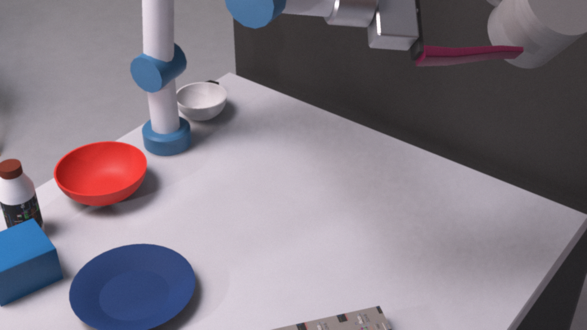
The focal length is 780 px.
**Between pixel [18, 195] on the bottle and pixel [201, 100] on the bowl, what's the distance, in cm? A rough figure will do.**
About 43 cm

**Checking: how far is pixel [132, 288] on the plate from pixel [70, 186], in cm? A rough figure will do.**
About 24 cm

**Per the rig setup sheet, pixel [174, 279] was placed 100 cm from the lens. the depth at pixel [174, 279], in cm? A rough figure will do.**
100 cm

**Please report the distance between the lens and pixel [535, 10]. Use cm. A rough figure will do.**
About 81 cm

